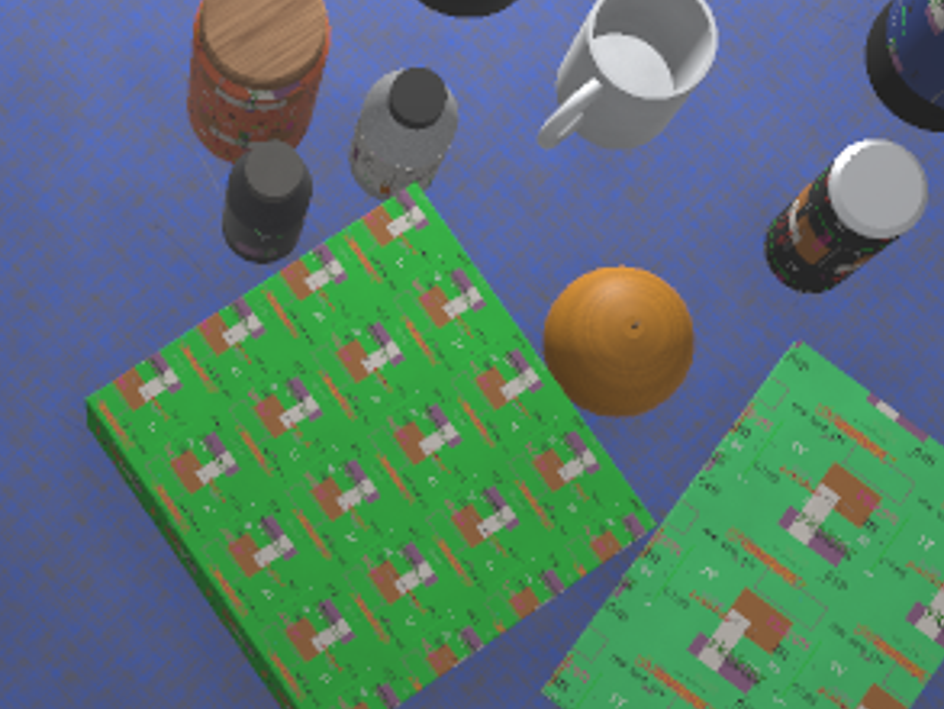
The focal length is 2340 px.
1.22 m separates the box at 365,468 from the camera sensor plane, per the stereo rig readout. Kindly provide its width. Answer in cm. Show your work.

Distance from the camera ≈ 122.0 cm, as given
Edges: (198, 582), (533, 353)
Size in pixels = √((533 - 198)² + (582 - 353)²) = 406 px
Real size = distance from the camera × size in pixels / focal length = 122.0 × 406 / 2340 = 21.2 cm
